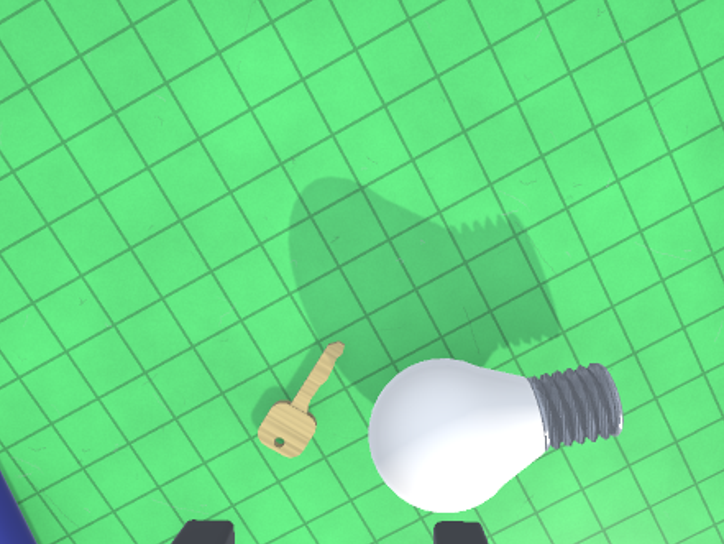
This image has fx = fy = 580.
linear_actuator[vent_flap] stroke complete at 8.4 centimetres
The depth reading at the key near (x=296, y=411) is 21.5 centimetres.
